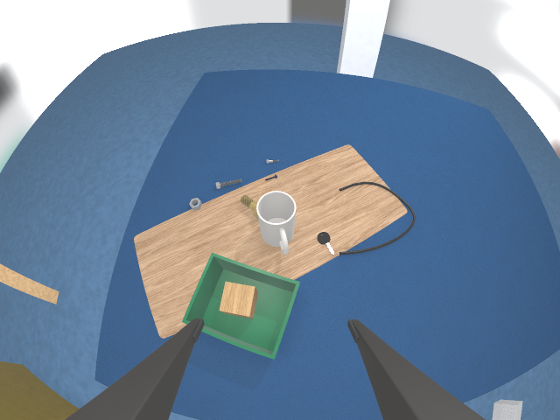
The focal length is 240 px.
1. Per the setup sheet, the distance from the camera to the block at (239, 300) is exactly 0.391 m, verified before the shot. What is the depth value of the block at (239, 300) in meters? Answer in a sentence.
That's 0.391 m.
